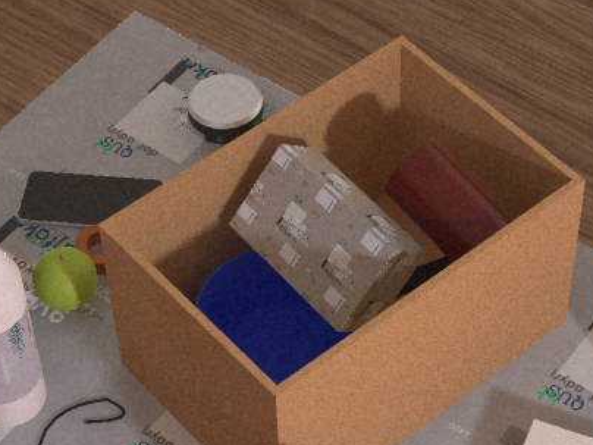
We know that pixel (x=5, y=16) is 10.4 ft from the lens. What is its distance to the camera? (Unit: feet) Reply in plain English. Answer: Pixel (x=5, y=16) has a depth from the camera of 10.4 ft.
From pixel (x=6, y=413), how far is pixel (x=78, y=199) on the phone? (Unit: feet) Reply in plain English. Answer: A string stretched from pixel (x=78, y=199) on the phone to pixel (x=6, y=413) would measure 0.9 ft.
